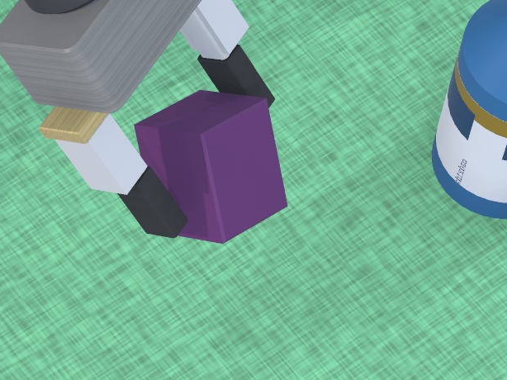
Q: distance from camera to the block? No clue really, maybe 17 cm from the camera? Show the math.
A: Real size ≈ 4.5 cm
Edge pixels: (166, 187), (274, 137)
Size in pixels = √((274 - 166)² + (187 - 137)²) = 119 px
Focal length ≈ 2830 px
Distance from the camera = focal length · real size / size in pixels = 2830 · 4.5 / 119 = 107.0 cm
